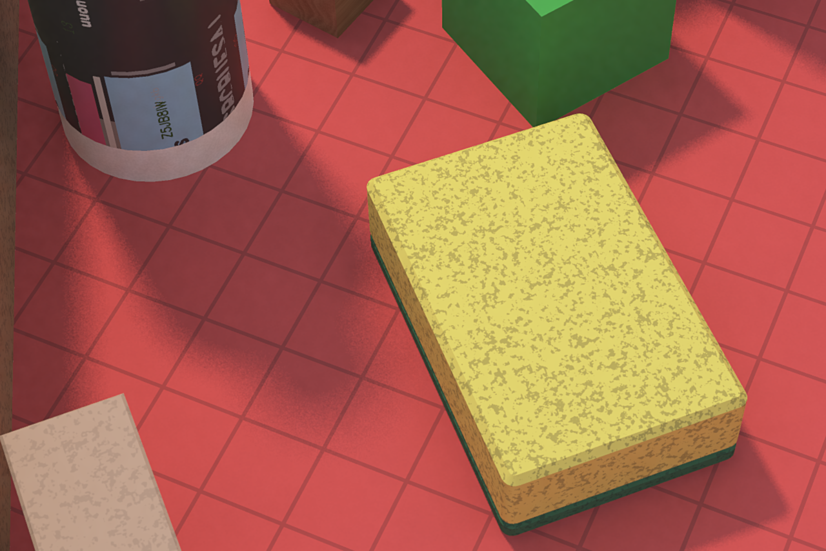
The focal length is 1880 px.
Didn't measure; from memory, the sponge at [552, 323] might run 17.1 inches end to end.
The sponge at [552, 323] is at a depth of 19.5 inches.
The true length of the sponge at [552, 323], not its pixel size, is 4.2 inches.
